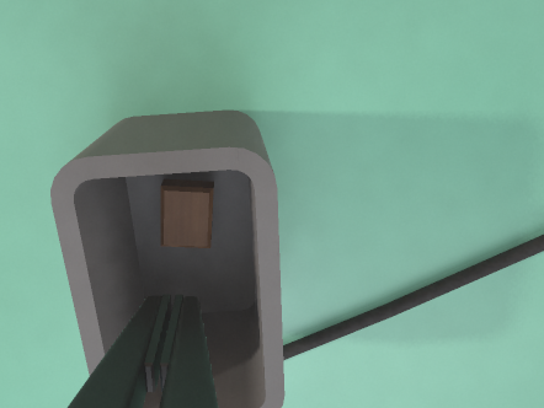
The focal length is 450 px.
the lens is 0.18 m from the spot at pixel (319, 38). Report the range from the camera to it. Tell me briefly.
Depth: 0.18 m.
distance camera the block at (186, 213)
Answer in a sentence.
It's 0.184 m away.
